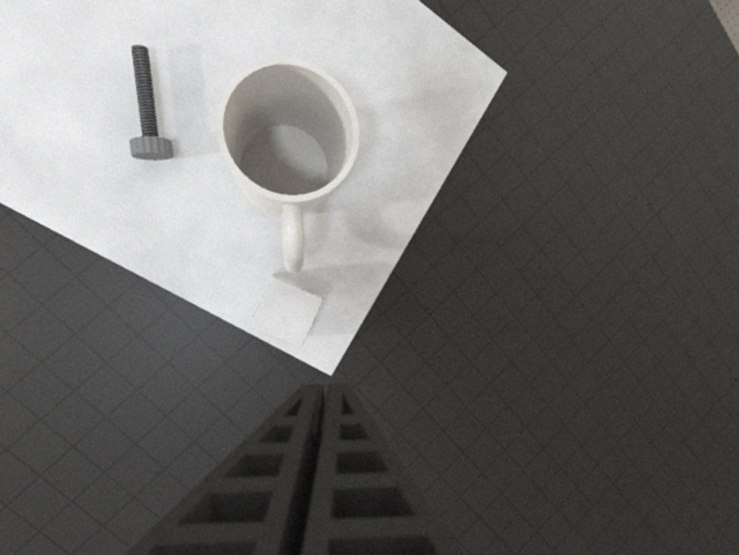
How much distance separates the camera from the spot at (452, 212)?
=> Approximately 322 millimetres.
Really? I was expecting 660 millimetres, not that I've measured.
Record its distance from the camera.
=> Approximately 322 millimetres.
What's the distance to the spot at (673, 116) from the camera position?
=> Approximately 362 millimetres.
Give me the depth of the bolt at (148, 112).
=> Approximately 256 millimetres.
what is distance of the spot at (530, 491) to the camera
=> Approximately 356 millimetres.
